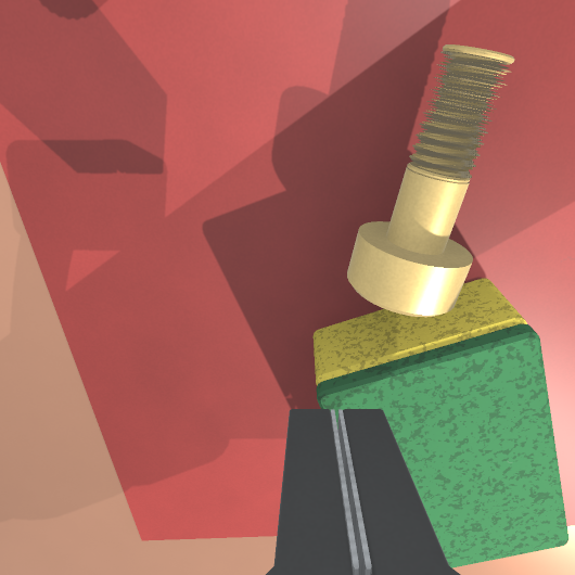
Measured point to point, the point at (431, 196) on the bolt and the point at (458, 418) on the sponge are 61 millimeters apart.
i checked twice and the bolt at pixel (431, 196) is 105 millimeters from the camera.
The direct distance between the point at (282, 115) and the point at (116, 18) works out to 46 millimeters.
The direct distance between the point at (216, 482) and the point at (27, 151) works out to 140 millimeters.
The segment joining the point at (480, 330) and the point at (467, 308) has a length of 11 millimeters.
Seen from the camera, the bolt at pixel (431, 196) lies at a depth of 105 millimeters.
